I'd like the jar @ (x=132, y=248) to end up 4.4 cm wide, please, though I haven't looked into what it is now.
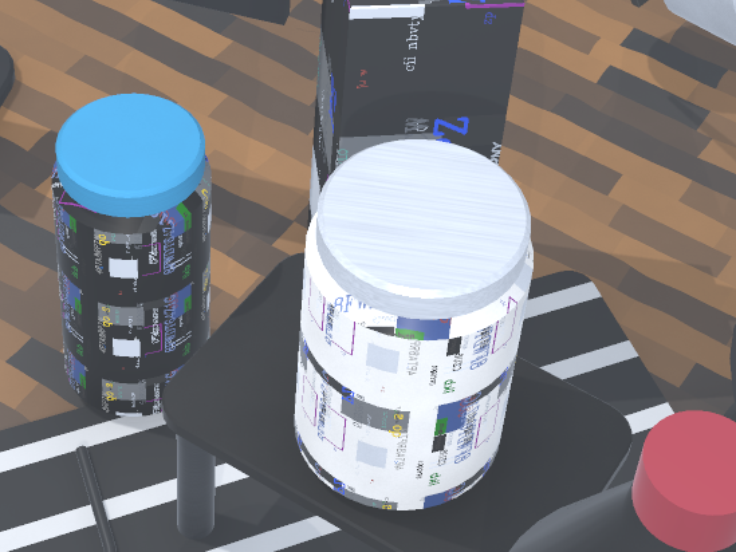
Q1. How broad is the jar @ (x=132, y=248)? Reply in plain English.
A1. Maybe 6.1 cm.

